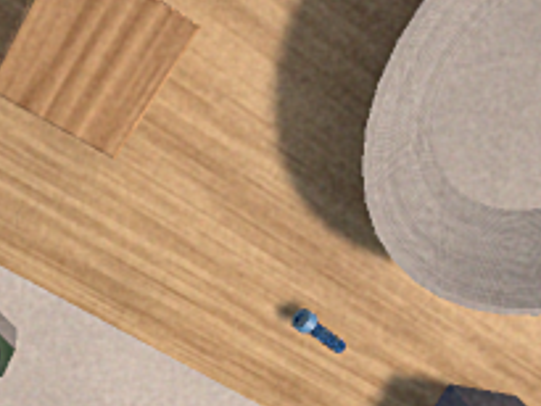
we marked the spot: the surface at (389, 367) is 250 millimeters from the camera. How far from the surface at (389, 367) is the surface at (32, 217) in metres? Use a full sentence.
In the real scene, the surface at (32, 217) and the surface at (389, 367) are separated by 0.145 meters, point to point.
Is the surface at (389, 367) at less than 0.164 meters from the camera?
no
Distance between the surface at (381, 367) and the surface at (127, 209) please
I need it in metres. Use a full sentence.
Measured in 3D, the distance from the surface at (381, 367) to the surface at (127, 209) is 0.117 meters.
